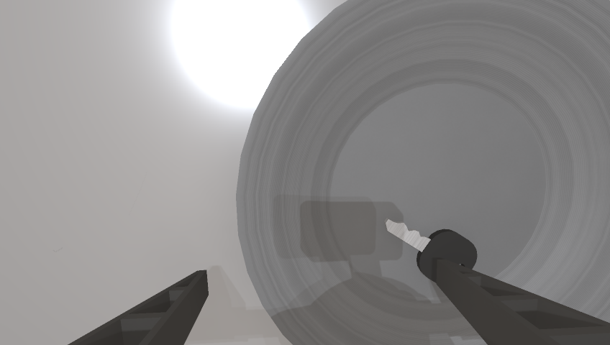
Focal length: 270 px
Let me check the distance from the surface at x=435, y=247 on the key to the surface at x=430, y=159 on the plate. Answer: approx. 43 mm
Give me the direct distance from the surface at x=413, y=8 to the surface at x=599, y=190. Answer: approx. 122 mm
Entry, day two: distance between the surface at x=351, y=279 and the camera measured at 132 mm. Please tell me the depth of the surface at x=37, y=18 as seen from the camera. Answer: approx. 116 mm
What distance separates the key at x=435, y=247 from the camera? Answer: approx. 130 mm
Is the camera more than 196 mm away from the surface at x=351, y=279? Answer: nope
